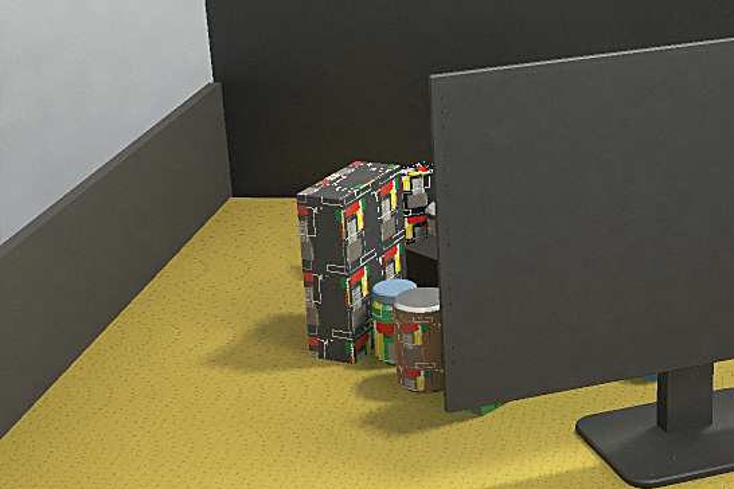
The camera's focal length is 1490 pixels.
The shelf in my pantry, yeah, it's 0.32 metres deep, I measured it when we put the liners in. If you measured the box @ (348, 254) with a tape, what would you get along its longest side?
0.24 metres.

